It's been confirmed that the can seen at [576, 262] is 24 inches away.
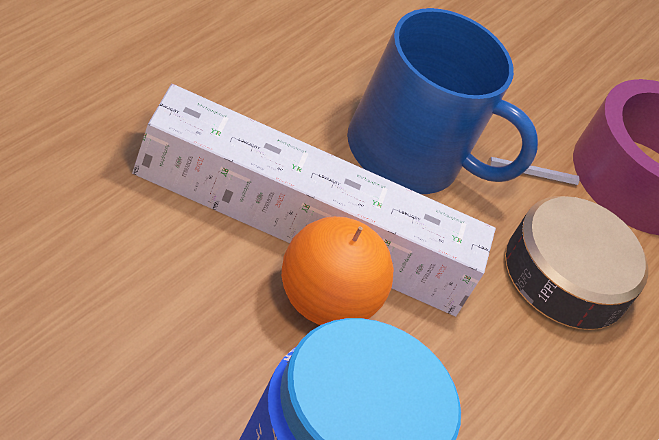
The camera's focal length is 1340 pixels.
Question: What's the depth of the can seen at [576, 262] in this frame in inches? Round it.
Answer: 24

